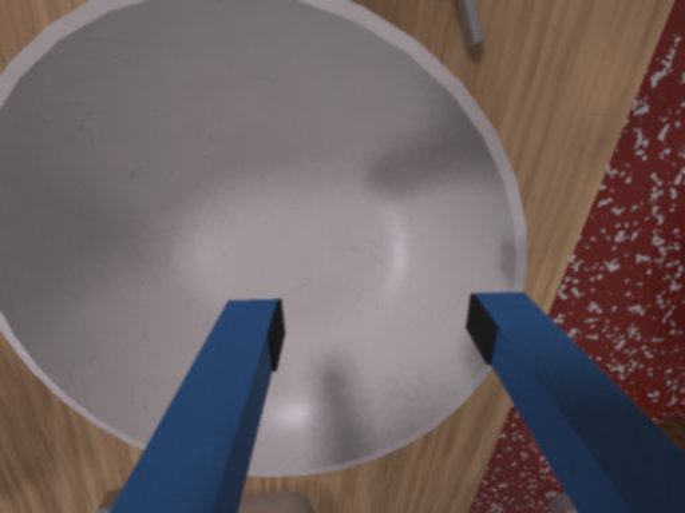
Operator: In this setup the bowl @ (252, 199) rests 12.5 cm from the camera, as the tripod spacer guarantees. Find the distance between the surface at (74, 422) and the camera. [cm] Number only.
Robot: 17.5
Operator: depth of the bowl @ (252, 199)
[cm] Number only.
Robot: 12.5
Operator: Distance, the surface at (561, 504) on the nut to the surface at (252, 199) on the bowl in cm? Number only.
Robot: 24.8
